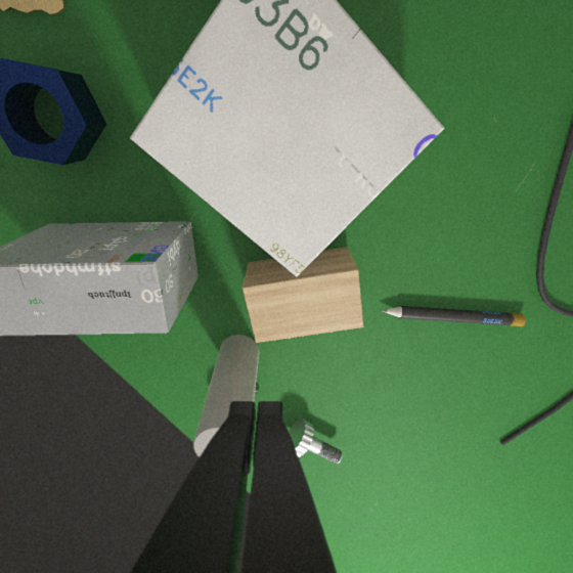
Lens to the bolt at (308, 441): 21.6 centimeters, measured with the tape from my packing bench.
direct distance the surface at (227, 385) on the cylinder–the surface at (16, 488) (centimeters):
177.8
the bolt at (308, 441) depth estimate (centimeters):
21.6
